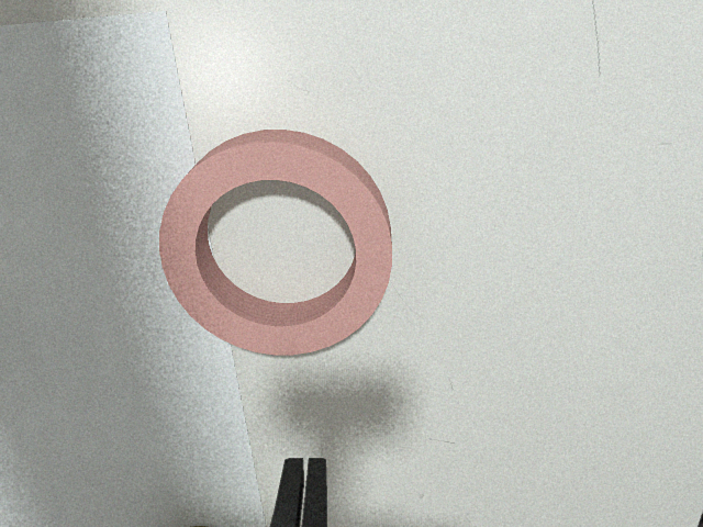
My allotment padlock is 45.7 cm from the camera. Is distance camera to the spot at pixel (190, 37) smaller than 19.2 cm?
no
